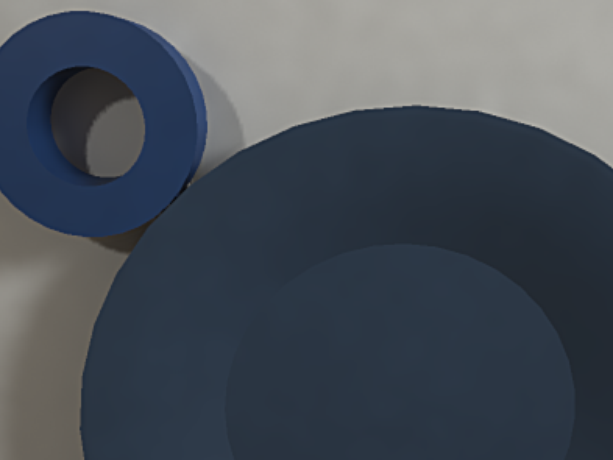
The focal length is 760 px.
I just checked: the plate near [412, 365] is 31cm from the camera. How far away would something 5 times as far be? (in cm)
155cm.
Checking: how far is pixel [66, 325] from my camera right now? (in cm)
31.4cm.
